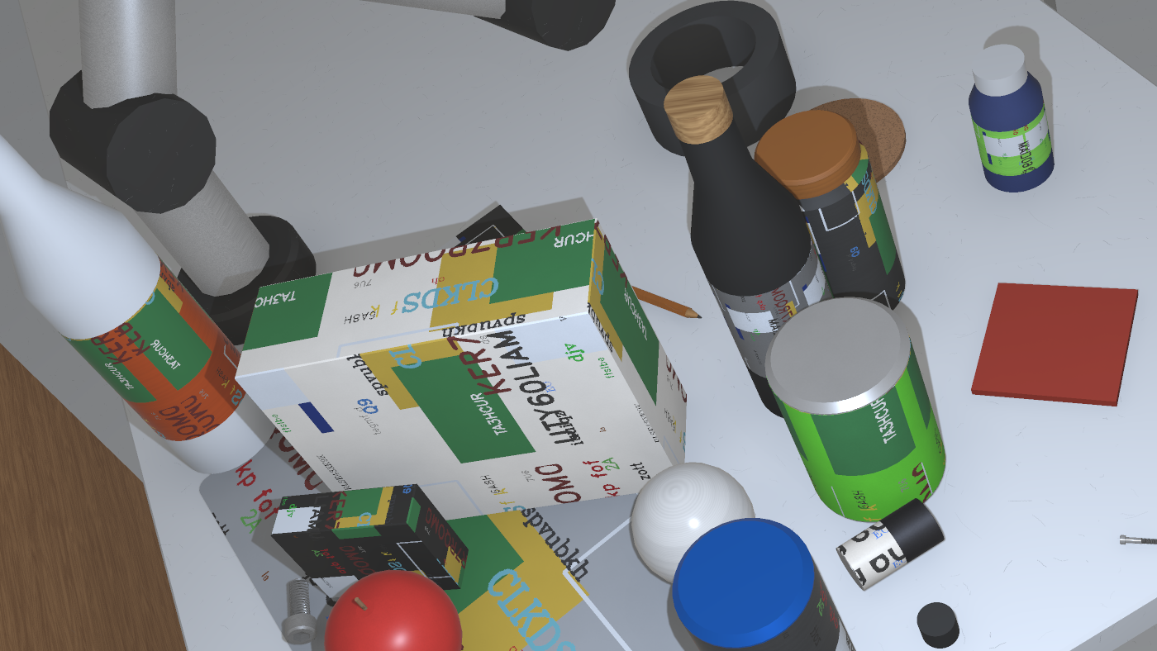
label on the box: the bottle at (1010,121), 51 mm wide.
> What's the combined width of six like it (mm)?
306 mm
